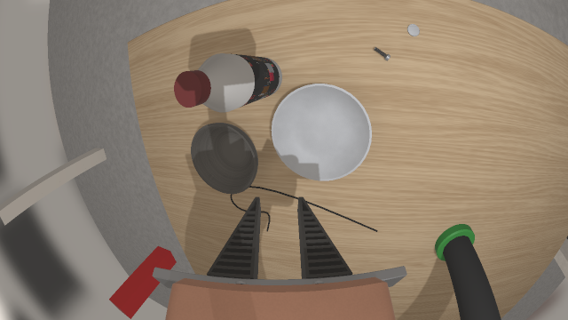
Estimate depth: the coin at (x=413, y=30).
215 mm
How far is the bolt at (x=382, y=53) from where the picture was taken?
238 mm
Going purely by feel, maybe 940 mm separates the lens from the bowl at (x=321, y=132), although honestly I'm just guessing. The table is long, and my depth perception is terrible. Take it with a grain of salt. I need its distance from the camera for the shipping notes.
308 mm
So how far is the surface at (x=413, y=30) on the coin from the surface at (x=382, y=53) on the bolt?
60 mm
